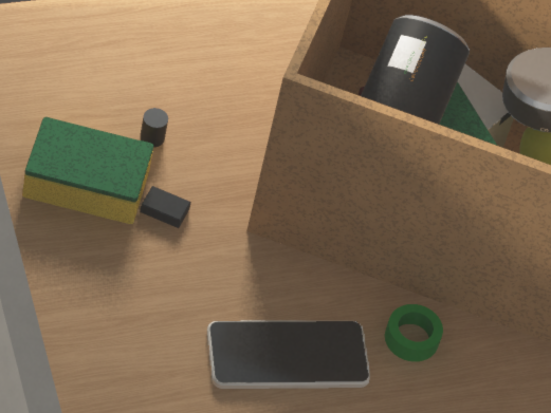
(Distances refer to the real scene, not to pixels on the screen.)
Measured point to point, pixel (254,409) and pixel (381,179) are 0.23 metres apart.
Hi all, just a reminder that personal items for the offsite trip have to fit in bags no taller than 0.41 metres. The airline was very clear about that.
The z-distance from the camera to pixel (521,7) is 2.22 metres.
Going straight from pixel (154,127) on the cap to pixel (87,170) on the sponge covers 0.09 metres.
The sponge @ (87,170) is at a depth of 2.15 metres.
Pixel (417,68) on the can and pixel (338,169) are 0.11 metres apart.
